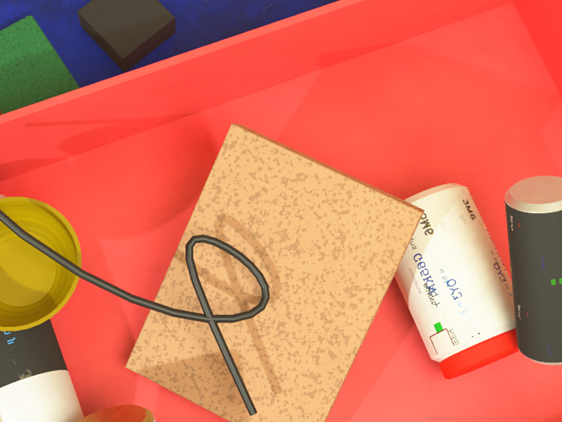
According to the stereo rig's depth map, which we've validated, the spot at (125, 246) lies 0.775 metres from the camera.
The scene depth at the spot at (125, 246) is 0.775 metres.
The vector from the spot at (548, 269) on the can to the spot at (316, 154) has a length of 0.218 metres.
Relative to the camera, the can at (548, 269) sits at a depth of 0.65 metres.
